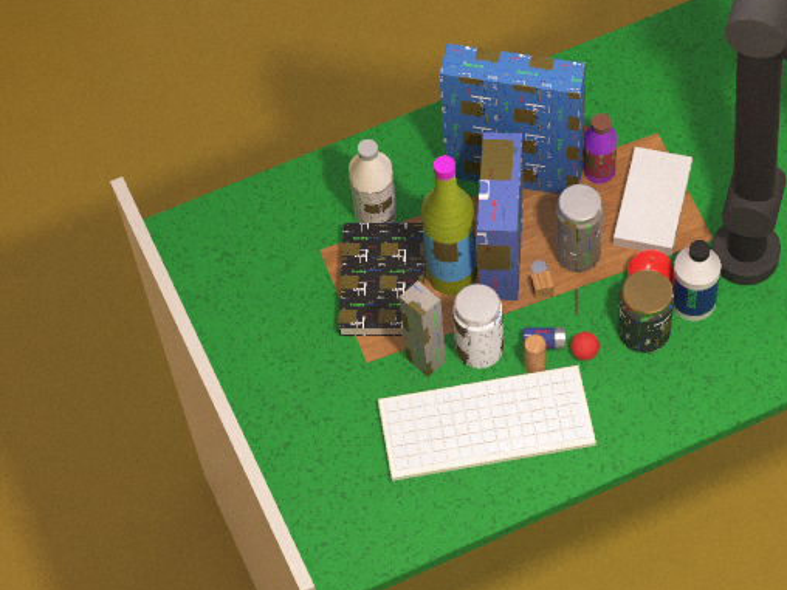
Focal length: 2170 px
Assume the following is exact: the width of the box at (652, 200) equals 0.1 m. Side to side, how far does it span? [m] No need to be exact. It's 0.1 m.
